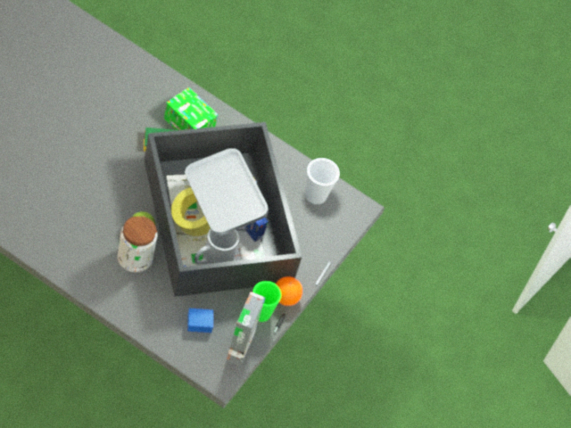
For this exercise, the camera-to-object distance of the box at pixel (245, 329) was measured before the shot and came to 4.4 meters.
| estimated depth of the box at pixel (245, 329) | 4.4 meters |
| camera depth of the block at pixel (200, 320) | 4.6 meters |
